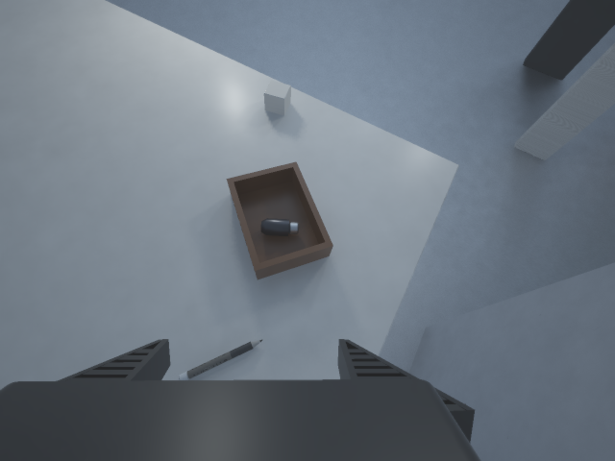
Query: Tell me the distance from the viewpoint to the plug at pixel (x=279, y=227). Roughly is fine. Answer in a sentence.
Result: I'd estimate 0.4 m.
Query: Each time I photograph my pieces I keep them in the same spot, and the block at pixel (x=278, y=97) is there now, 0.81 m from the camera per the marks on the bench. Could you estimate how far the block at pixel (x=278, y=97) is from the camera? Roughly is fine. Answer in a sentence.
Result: The depth is 0.81 m.
